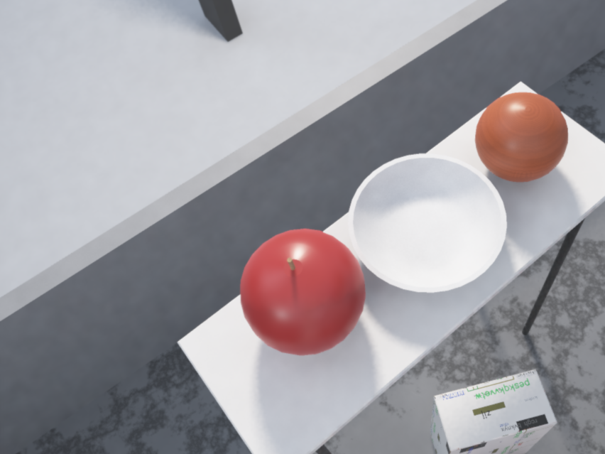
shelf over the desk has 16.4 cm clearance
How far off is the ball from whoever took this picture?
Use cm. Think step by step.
Physical size ≈ 5.4 cm
Edges: (475, 137), (567, 137)
Size in the image = 567 - 475 = 92 px
Focal length ≈ 610 px
Distance from the camera = focal length × physical size / size in the image = 610 × 5.4 / 92 = 35.8 cm
